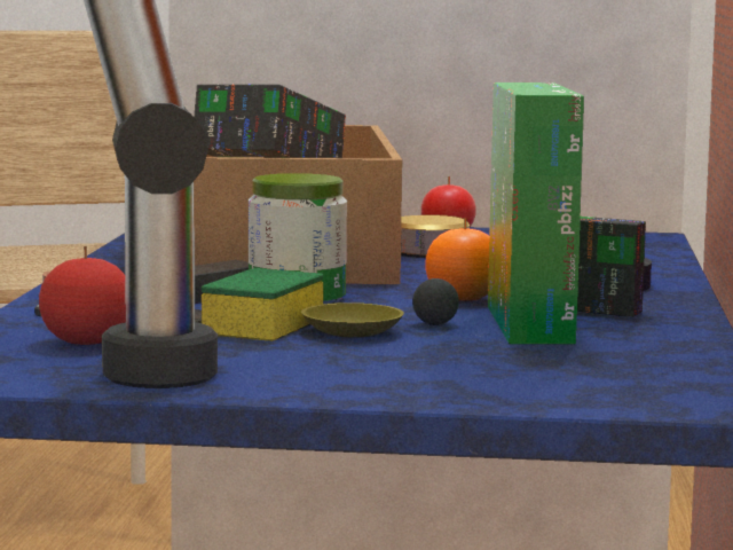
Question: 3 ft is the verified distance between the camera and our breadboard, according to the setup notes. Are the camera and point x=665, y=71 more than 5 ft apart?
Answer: Yep

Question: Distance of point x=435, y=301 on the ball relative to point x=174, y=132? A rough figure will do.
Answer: 1 ft

